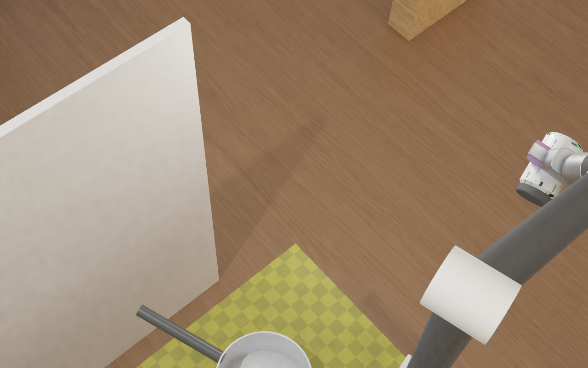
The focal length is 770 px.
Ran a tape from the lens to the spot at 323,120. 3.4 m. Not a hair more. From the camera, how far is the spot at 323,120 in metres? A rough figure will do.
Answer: 3.4 m
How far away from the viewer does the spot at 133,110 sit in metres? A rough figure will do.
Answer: 1.8 m
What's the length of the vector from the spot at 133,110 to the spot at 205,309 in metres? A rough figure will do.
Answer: 1.3 m
